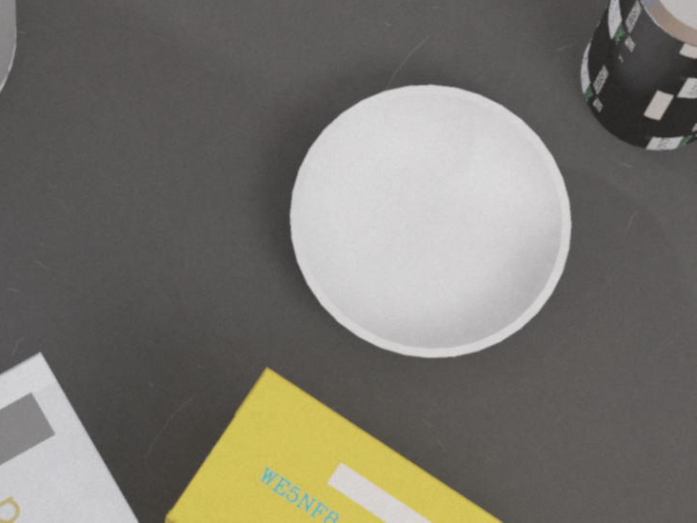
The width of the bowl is 0.1m.
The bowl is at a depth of 1.3m.
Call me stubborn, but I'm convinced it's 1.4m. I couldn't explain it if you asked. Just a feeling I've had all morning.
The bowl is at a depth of 1.3m.
